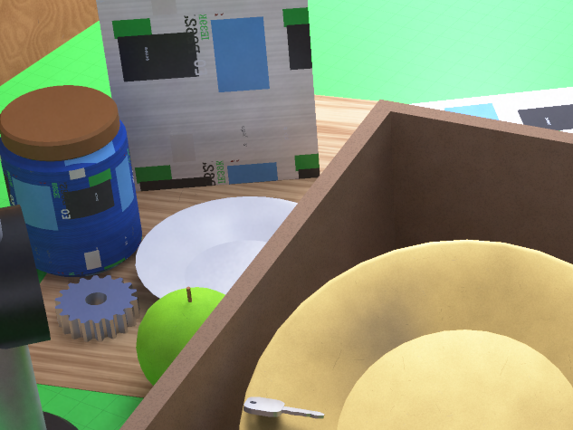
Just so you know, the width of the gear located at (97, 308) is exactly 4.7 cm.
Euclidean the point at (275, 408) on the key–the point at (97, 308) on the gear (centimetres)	22.2
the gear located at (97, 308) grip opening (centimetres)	4.7
